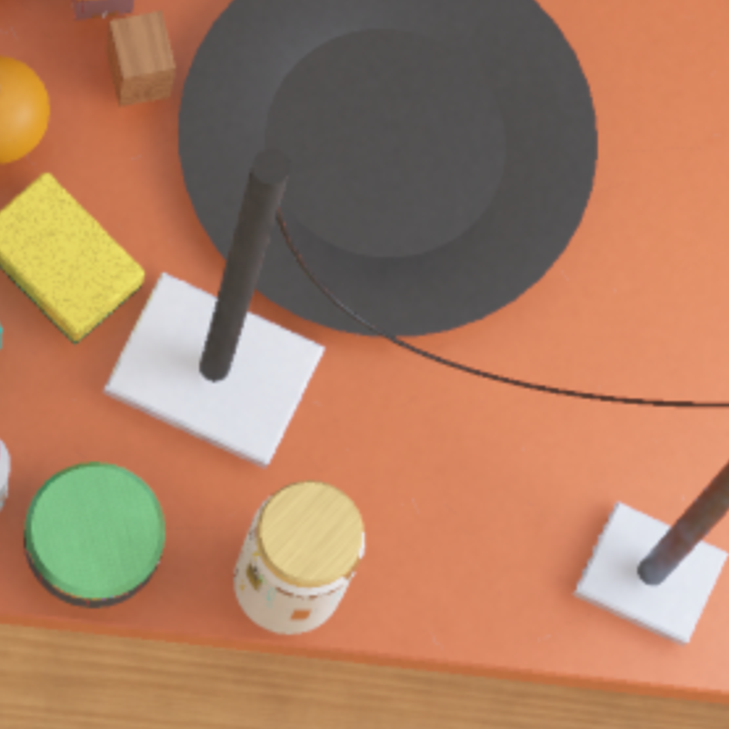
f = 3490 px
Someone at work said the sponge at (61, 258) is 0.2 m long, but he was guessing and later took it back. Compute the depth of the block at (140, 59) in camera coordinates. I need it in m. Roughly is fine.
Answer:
2.1 m
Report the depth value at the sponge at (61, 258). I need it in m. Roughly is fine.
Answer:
2.1 m
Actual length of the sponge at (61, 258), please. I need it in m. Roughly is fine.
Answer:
0.1 m
